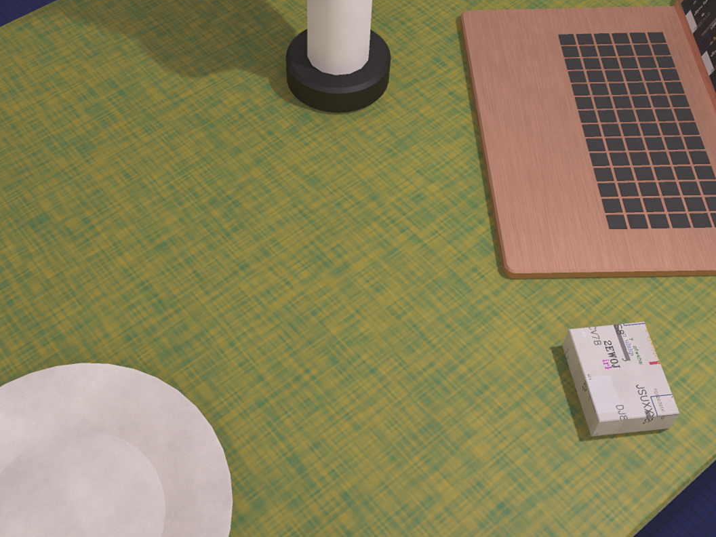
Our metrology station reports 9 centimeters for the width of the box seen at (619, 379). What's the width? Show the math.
True size = 9.0 cm (from the question)
Answer: 9.0 cm
